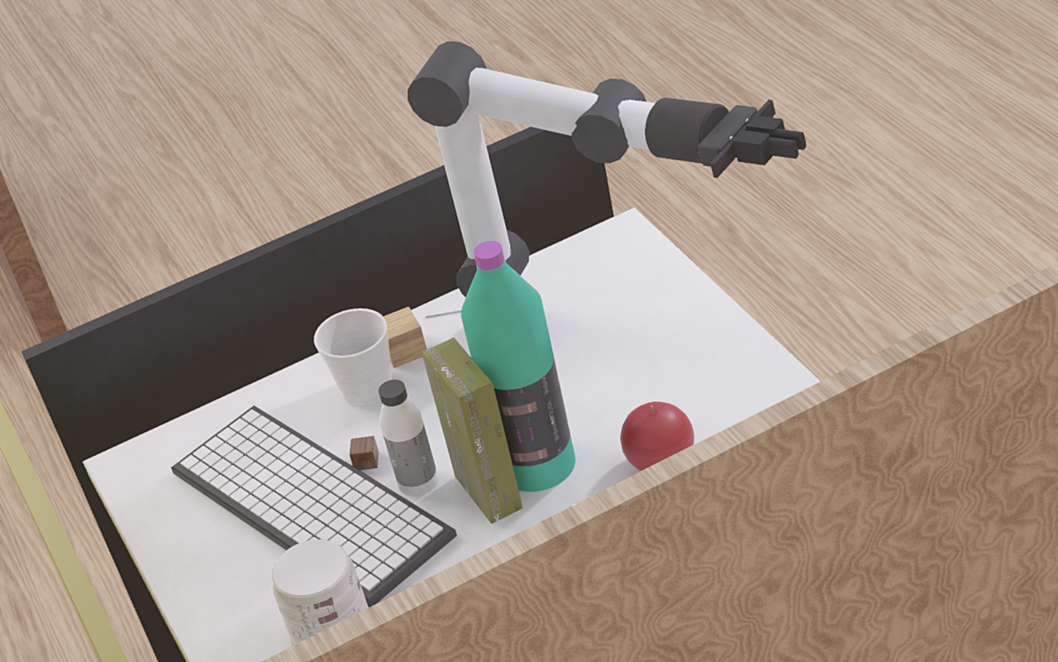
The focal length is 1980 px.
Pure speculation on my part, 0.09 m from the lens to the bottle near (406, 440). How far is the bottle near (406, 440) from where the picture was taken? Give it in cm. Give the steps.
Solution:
Real size ≈ 4.7 cm
Edge pixels: (385, 443), (425, 431)
Size in the image = √((425 − 385)² + (443 − 431)²) = 42 px
Depth = focal length × real size ÷ size in the image = 1980 × 4.7 ÷ 42 = 221.6 cm
